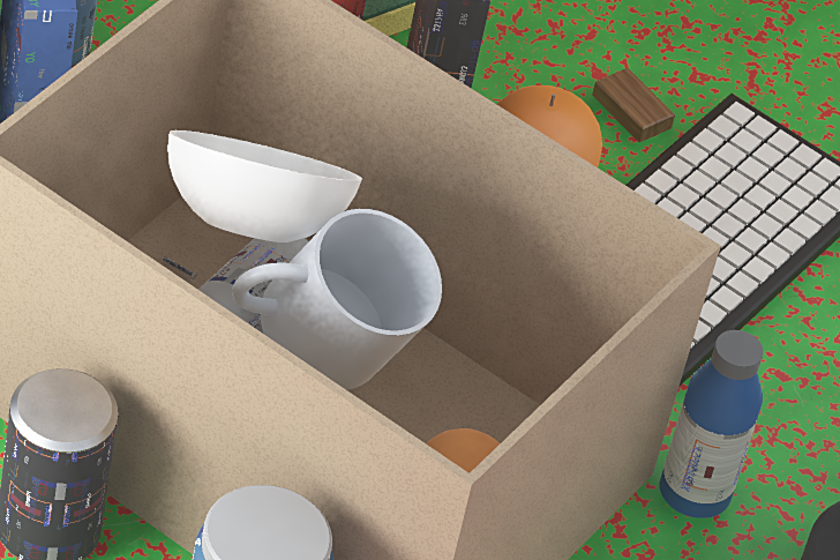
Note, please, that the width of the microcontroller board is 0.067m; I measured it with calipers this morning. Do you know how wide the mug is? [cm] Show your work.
Distance from the camera ≈ 245.0 cm
Edges: (284, 347), (409, 227)
Size in pixels = √((409 − 284)² + (347 − 227)²) = 173 px
Focal length ≈ 3980 px
Actual size = distance from the camera × size in pixels ÷ focal length = 245.0 × 173 ÷ 3980 = 10.6 cm
